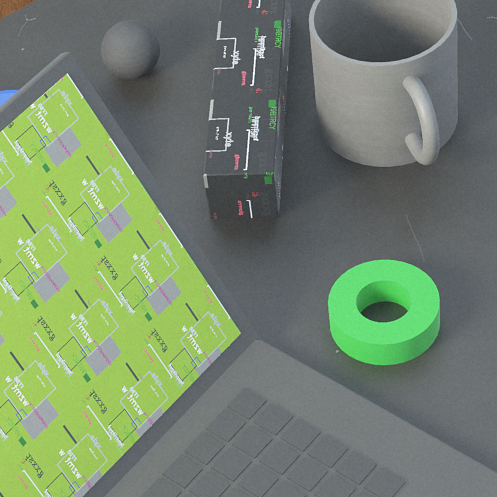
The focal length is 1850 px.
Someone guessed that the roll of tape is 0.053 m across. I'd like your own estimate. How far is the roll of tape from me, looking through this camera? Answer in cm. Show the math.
Physical size: about 6.3 cm
Edge pixels: (329, 317), (439, 307)
Size in the image = sqrt((439 - 329)^2 + (317 - 307)^2) = 110 px
Depth = focal length * physical size / size in the image = 1850 * 6.3 / 110 = 106.0 cm
